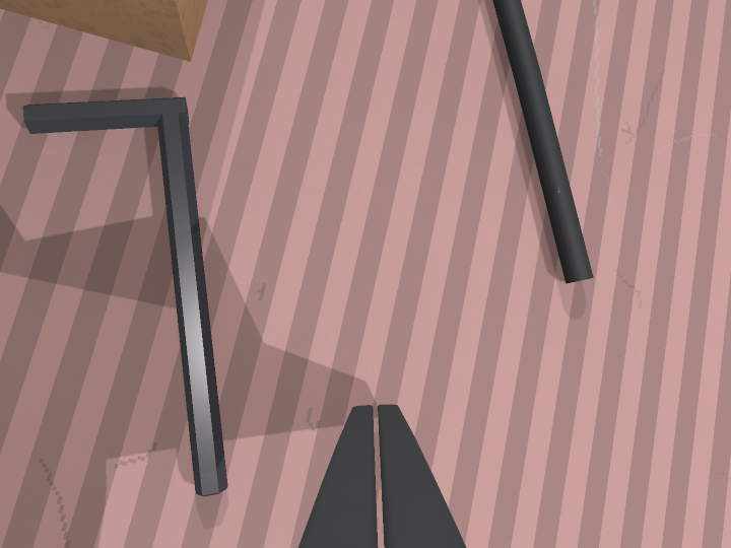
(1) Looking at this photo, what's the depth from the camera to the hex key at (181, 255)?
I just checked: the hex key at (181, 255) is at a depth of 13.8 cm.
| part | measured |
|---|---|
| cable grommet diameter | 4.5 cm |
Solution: 13.8 cm
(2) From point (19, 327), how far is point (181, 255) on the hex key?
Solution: 4.4 cm
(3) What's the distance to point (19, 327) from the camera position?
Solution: 13.5 cm
